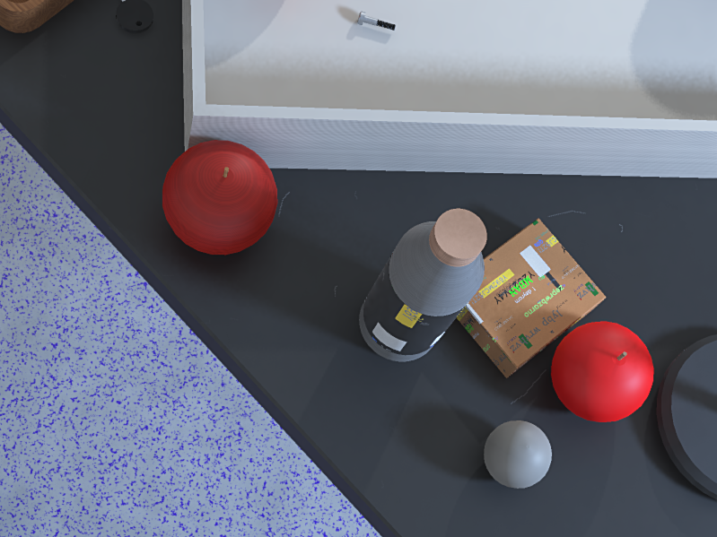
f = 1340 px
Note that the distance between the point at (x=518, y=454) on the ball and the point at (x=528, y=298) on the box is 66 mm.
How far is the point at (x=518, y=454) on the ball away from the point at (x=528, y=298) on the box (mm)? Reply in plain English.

The segment joining the point at (x=518, y=454) on the ball and the point at (x=528, y=298) on the box has a length of 66 mm.

